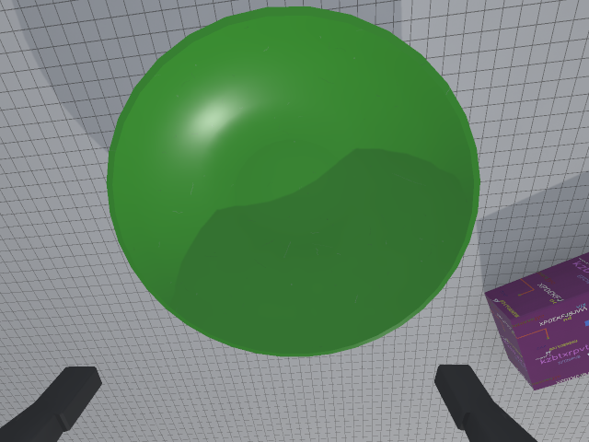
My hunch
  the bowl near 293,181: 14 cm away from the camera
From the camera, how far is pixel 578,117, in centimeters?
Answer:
16.8 cm.
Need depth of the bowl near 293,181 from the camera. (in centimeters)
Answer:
18.3 cm.
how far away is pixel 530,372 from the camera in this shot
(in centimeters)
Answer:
21.3 cm.
